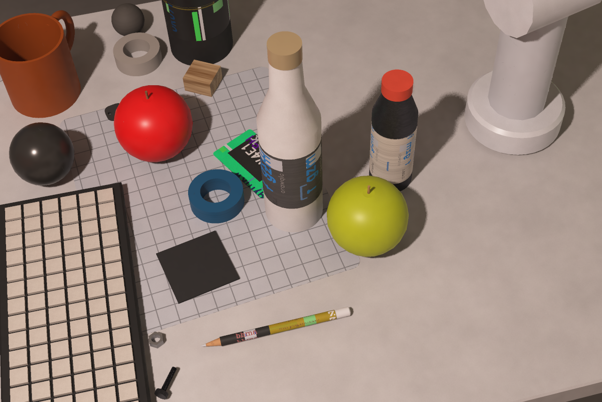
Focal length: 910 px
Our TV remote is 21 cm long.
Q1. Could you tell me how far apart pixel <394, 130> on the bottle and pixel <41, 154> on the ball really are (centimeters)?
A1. It's about 35.9cm.

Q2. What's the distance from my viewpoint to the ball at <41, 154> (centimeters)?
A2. About 92.7cm from the camera.

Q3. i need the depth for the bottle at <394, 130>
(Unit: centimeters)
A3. The camera is 87.9cm from the bottle at <394, 130>.

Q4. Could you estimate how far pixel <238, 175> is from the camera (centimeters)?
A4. 97.5cm, roughly.

